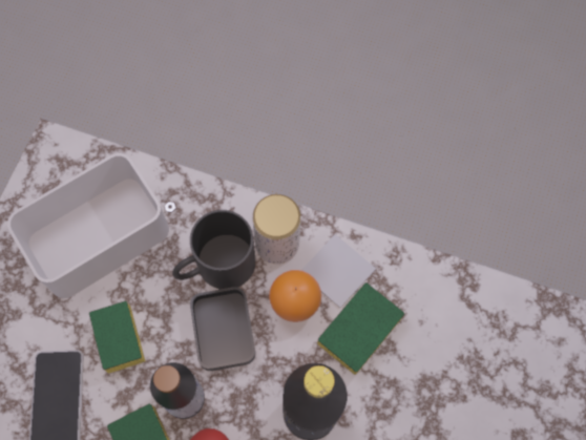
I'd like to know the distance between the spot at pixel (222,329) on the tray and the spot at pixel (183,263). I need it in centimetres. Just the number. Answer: 12.4
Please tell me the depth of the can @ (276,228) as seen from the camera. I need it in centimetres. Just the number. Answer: 106
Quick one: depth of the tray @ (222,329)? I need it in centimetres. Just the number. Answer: 113.2
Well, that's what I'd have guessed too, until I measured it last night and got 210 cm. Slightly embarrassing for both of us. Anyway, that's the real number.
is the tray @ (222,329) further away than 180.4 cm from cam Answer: Yep.
